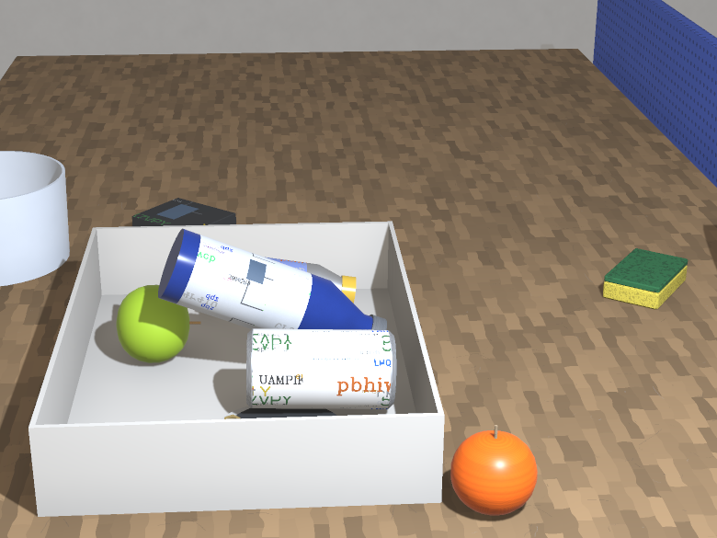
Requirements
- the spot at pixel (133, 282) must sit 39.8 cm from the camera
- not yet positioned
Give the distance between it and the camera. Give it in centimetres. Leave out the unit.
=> 132.2
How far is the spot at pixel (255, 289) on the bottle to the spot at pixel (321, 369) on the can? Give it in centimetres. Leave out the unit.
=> 9.4
